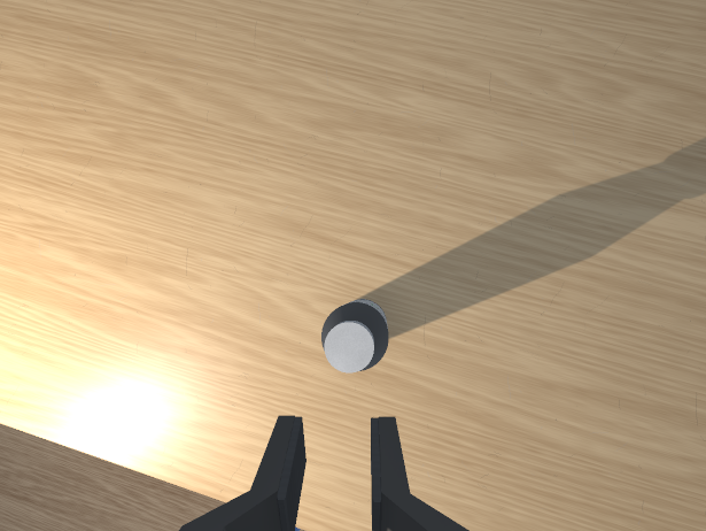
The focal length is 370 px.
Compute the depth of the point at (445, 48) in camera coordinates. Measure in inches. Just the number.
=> 15.3
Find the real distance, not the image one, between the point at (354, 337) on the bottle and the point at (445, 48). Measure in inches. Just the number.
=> 13.1
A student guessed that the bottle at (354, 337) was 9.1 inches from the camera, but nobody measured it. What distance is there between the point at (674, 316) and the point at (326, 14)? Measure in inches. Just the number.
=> 18.4
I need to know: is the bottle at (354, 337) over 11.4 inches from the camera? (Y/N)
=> N
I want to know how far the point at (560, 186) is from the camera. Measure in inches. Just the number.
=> 14.6
